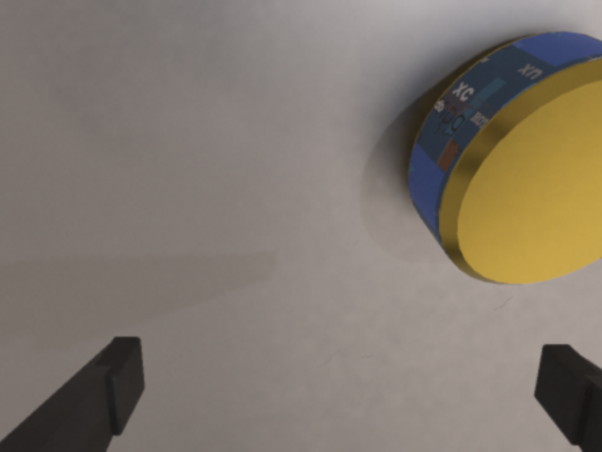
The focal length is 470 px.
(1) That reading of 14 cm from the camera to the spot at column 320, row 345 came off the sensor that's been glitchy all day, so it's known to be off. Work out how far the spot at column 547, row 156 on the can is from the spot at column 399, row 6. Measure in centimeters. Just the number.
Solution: 6.3
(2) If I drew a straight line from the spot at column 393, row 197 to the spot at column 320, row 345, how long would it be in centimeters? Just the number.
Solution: 8.7
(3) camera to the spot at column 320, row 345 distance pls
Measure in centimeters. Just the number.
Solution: 22.9
